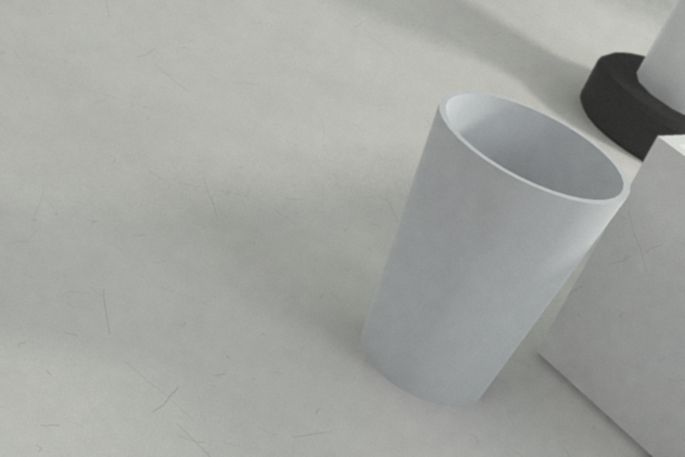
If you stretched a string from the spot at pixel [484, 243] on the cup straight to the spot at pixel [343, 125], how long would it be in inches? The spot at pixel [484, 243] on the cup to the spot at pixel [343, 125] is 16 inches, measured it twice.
The vector from the spot at pixel [484, 243] on the cup to the spot at pixel [343, 125] has a length of 16 inches.
